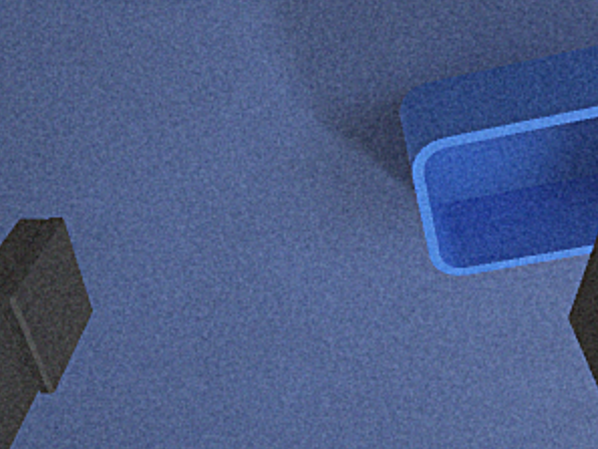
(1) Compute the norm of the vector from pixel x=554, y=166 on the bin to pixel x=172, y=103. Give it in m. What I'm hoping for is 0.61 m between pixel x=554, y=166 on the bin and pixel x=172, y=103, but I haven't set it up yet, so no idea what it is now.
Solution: 0.228 meters
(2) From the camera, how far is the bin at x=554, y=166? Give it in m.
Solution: 0.319 meters
